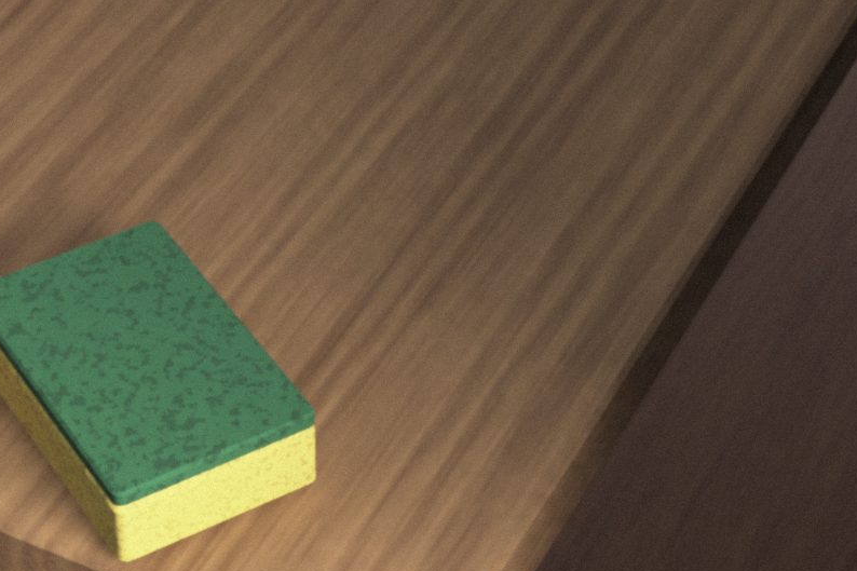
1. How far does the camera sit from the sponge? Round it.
~77 cm.
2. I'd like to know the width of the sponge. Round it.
~7 cm.
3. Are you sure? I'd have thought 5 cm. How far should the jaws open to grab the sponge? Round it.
~7 cm.
